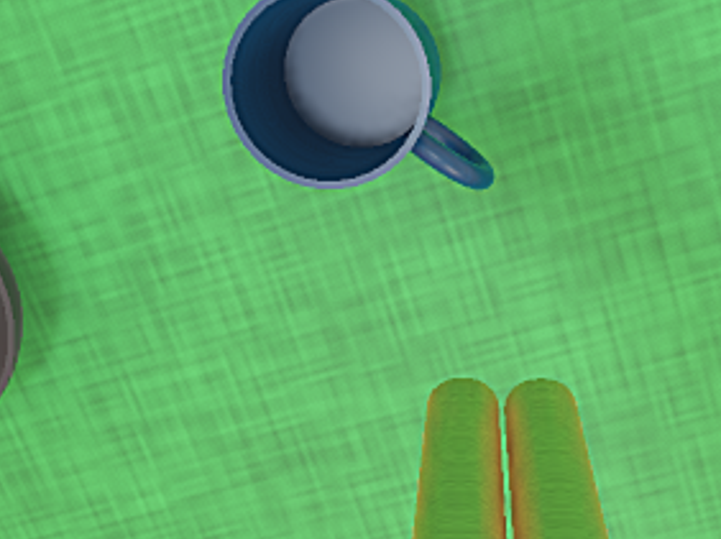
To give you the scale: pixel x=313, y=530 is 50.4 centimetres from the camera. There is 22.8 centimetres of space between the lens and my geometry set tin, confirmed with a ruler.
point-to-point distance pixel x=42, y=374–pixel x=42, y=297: 4.6 centimetres
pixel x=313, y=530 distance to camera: 50.4 centimetres
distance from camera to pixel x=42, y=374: 49.7 centimetres
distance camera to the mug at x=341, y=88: 41.9 centimetres
